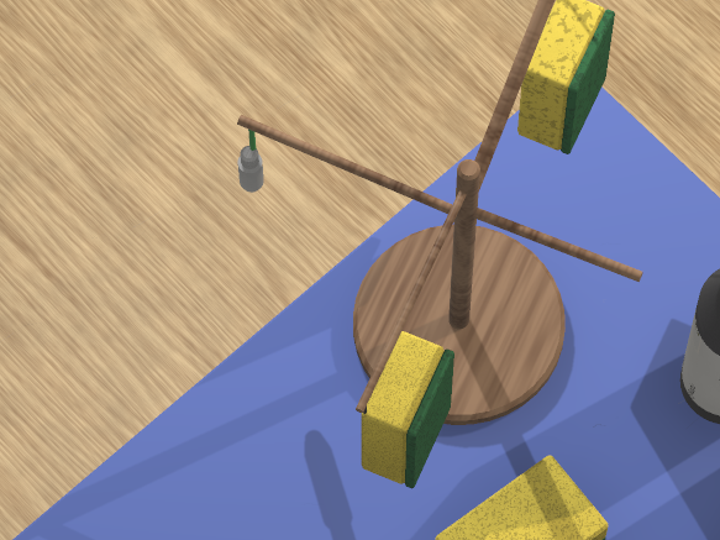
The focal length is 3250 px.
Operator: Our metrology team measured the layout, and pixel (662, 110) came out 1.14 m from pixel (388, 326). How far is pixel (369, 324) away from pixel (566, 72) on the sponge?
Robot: Around 0.24 m.
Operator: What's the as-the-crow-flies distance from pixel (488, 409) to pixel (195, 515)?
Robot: Around 0.2 m.
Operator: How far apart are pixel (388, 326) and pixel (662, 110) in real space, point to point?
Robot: 1.14 m.
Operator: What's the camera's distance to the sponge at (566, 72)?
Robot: Around 1.99 m.
